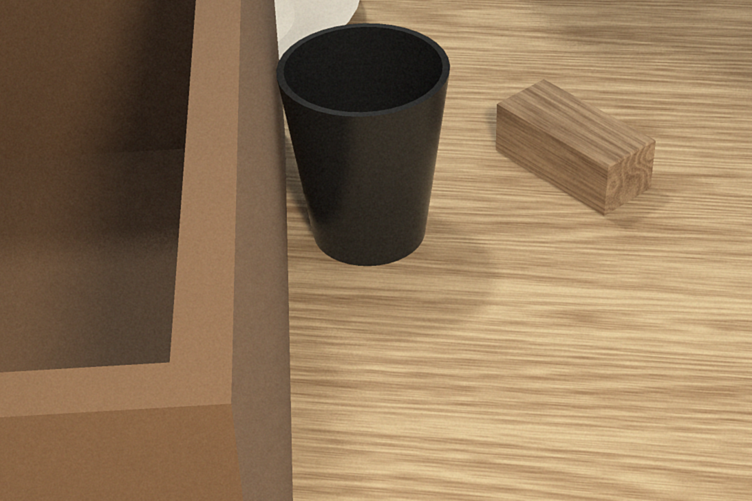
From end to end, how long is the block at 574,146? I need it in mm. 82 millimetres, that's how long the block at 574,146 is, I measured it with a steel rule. 82 millimetres
